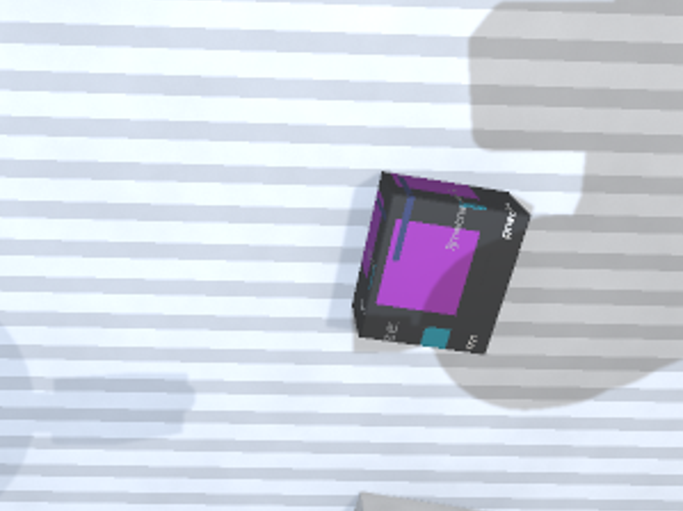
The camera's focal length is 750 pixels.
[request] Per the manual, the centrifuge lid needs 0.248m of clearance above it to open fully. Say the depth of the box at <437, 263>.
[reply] 0.34m
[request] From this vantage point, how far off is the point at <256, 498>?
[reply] 0.425m
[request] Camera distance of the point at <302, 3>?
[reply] 0.336m
